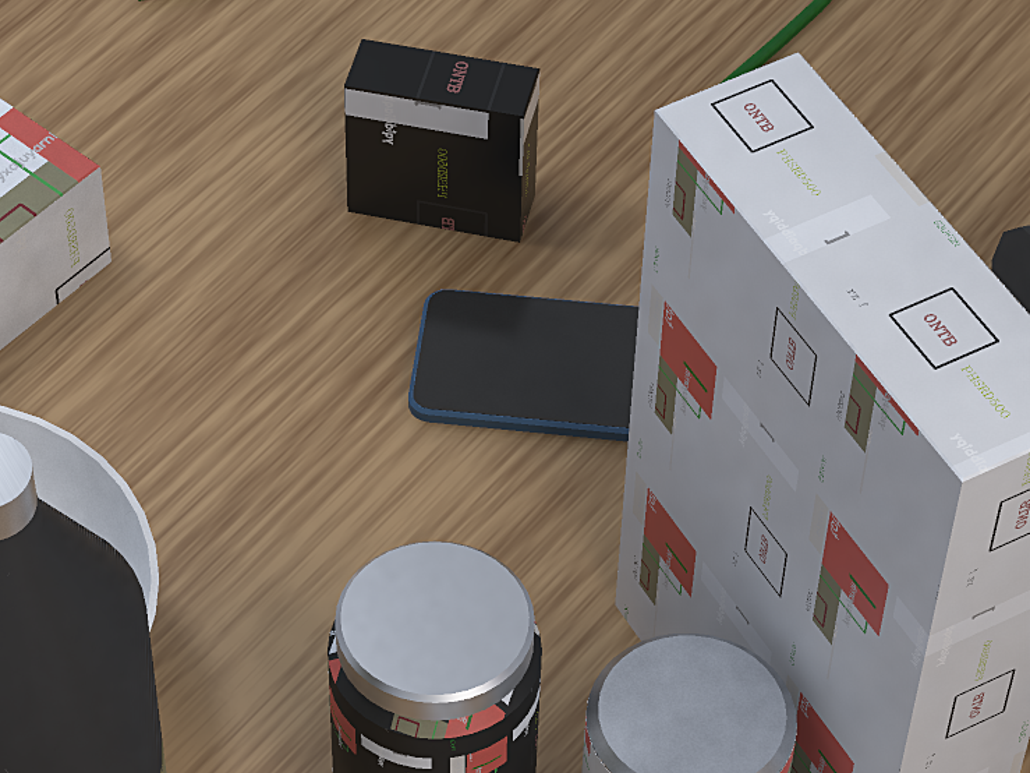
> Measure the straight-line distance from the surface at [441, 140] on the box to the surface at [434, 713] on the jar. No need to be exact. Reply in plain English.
A straight line from the surface at [441, 140] on the box to the surface at [434, 713] on the jar would be 35 cm long.
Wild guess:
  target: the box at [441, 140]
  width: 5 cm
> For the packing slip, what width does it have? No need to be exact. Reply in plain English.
Width-wise, the box at [441, 140] comes in at 8 cm.
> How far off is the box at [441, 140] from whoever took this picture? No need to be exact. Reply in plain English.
The camera sees the box at [441, 140] at a depth of 138 cm.
